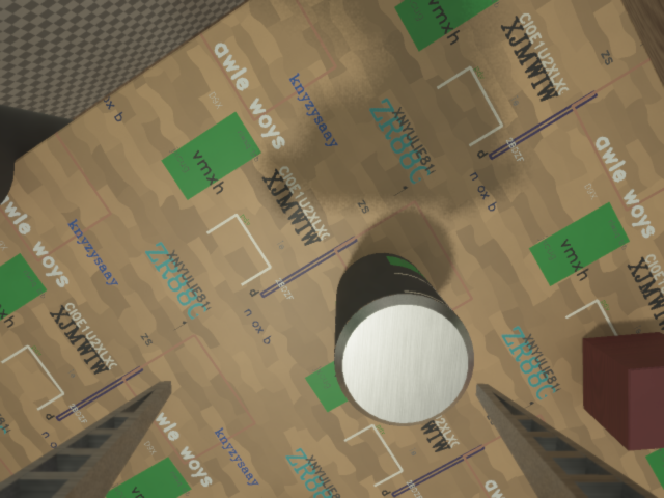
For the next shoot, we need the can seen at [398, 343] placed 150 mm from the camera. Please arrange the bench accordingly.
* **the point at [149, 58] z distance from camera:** 955 mm
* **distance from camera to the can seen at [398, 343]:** 208 mm
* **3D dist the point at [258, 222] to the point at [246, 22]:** 134 mm
